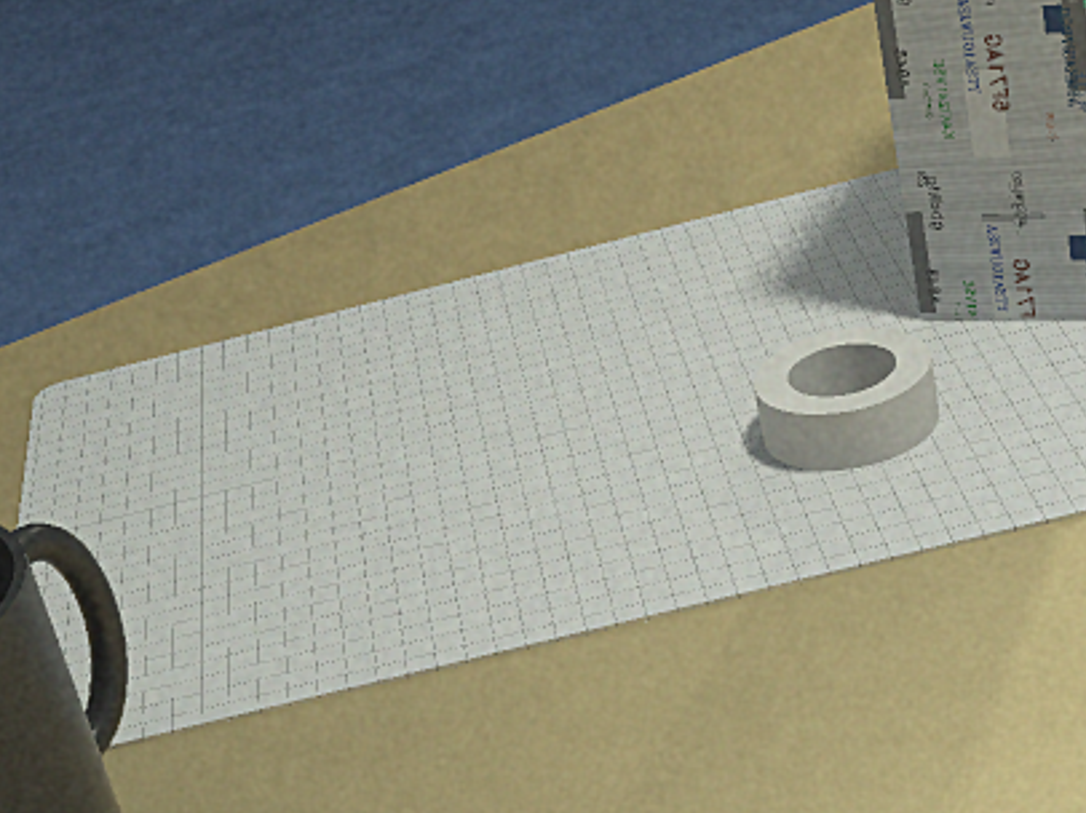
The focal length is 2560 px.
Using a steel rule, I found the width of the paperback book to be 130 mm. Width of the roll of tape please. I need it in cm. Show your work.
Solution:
Depth ≈ 74.5 cm
Edges: (761, 413), (935, 384)
Size in the image = sqrt((935 - 761)^2 + (413 - 384)^2) = 176 px
Actual size = depth * size in the image / focal length = 74.5 * 176 / 2560 = 5.1 cm
